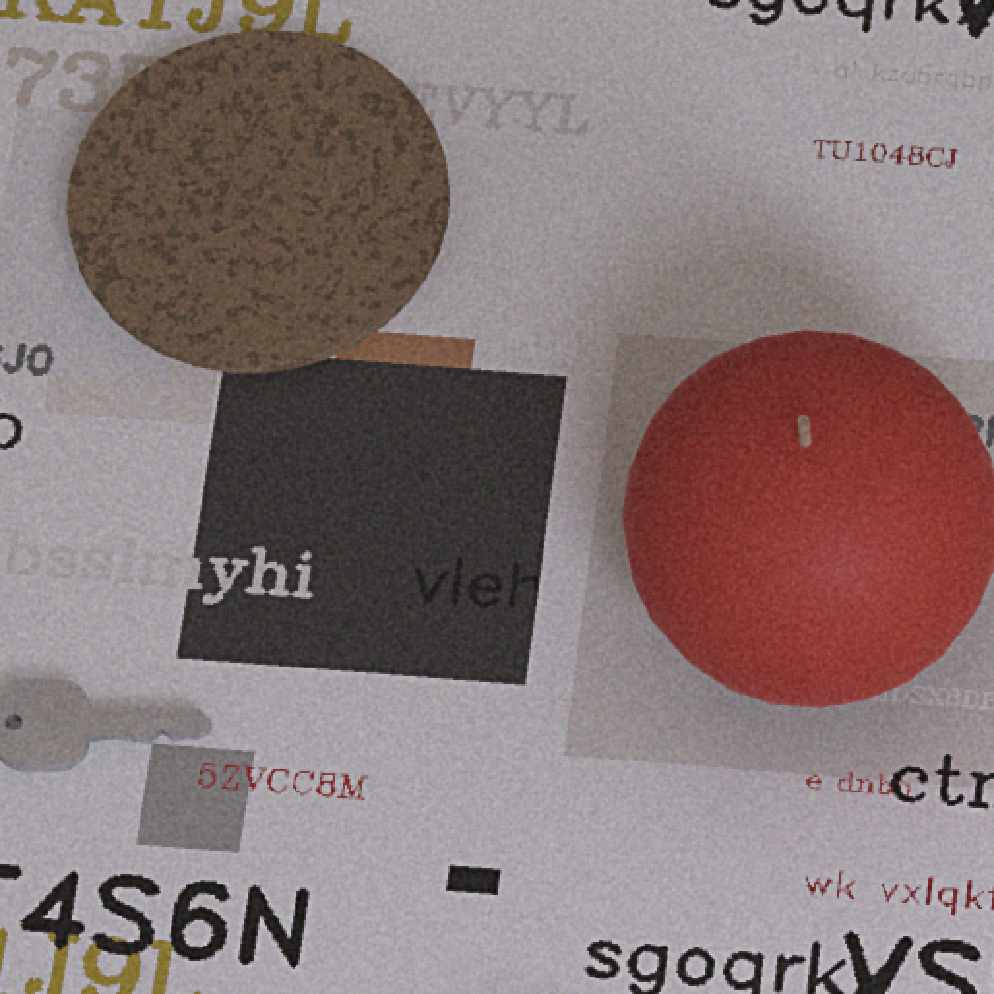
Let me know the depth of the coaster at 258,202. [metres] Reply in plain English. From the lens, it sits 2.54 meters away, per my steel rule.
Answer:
The coaster at 258,202 has a depth from the camera of 2.54 meters.
